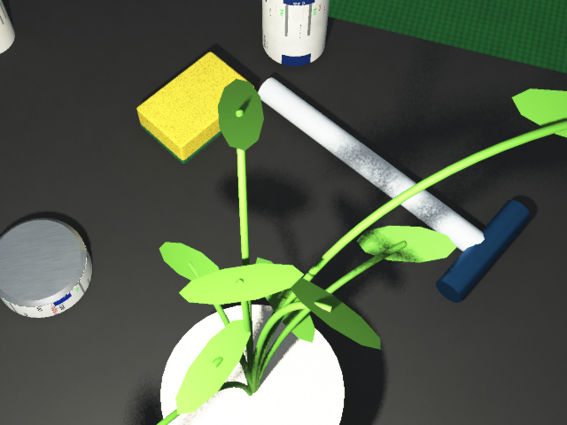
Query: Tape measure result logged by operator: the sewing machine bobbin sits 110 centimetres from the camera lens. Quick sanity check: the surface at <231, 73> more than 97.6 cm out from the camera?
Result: No.
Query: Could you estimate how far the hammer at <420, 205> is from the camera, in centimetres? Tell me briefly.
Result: Close to 75.3 cm.
